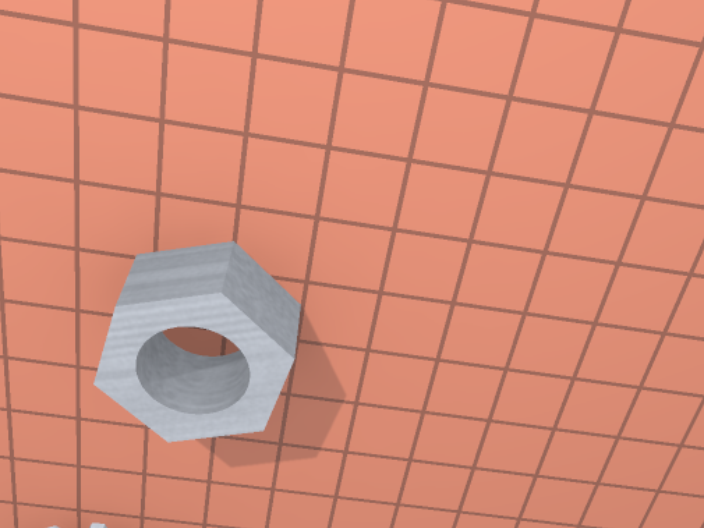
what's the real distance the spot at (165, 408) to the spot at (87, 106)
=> around 0.045 m
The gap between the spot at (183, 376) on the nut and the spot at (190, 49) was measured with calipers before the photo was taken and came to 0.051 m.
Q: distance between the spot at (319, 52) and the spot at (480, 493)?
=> around 0.087 m
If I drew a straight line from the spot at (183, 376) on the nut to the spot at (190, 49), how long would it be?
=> 0.051 m
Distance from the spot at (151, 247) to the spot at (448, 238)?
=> around 0.044 m
